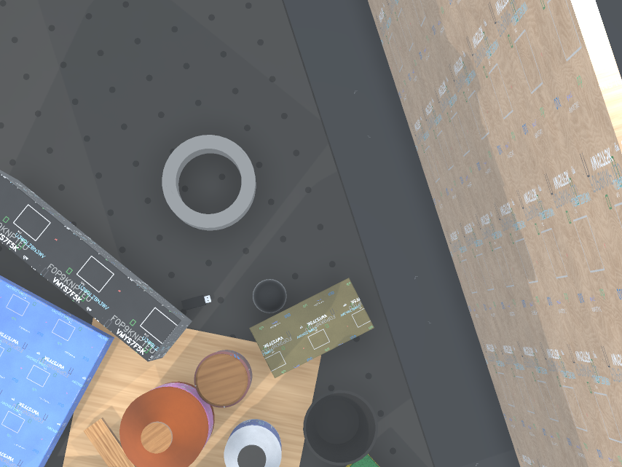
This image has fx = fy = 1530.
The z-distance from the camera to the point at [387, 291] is 2.68 m.
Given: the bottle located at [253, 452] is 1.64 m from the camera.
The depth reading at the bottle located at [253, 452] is 1.64 m.
